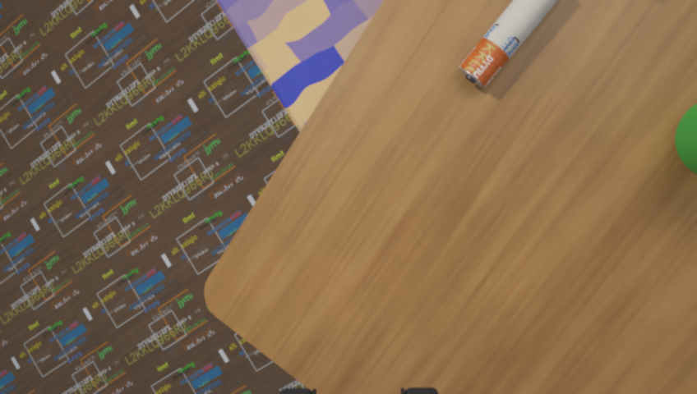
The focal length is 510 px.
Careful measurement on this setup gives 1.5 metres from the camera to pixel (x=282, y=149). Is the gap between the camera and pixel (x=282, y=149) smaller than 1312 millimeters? no
